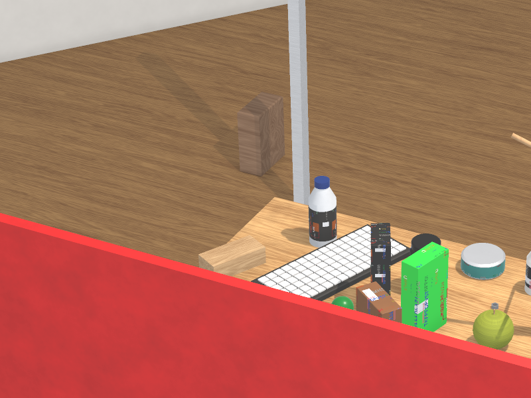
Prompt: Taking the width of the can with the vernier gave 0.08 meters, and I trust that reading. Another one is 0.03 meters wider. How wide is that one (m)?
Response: 0.11 meters

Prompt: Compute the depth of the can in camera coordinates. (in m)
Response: Approx. 3.02 meters

